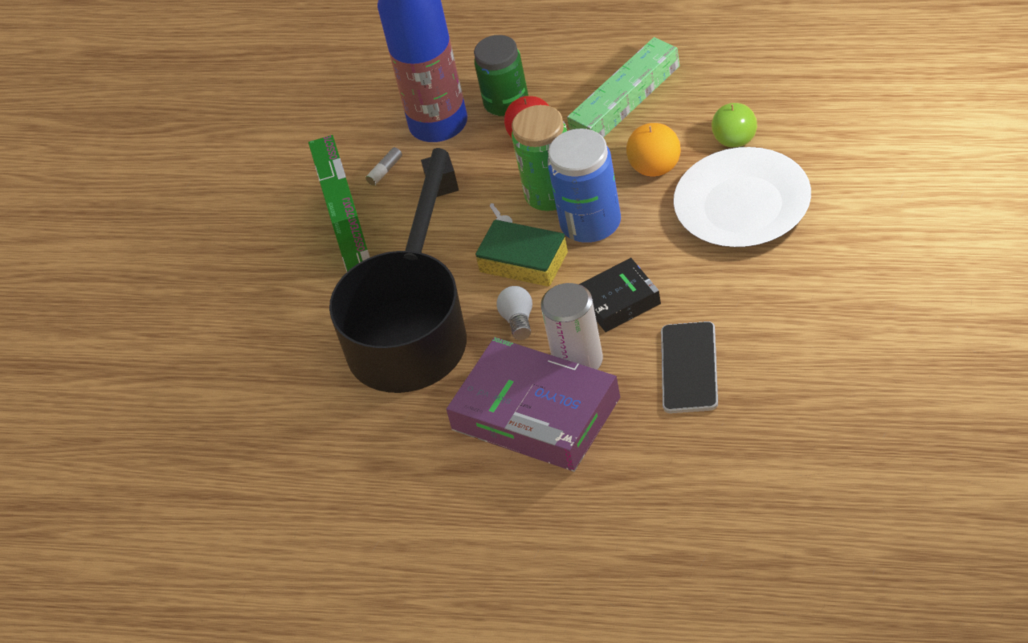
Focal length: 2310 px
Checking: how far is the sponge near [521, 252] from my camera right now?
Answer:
10.2 ft.
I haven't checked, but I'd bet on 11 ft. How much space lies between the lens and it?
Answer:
10.2 ft.
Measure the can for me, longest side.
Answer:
0.3 ft.
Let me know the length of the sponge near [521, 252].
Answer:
0.4 ft.
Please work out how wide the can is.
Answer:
0.2 ft.
